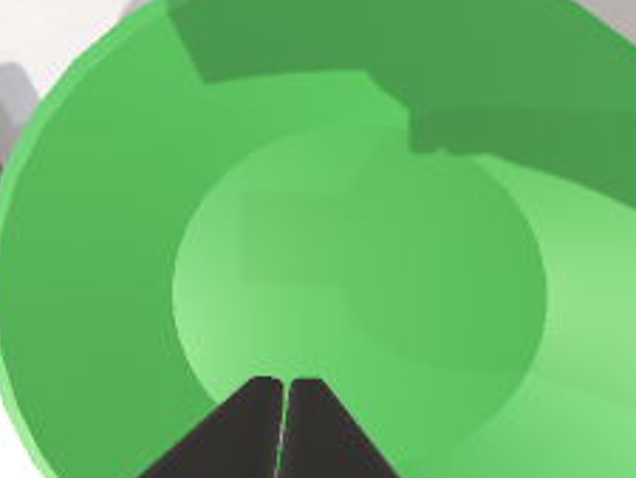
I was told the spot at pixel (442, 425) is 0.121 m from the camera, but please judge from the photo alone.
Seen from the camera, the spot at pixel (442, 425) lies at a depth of 0.164 m.
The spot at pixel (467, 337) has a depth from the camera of 0.155 m.
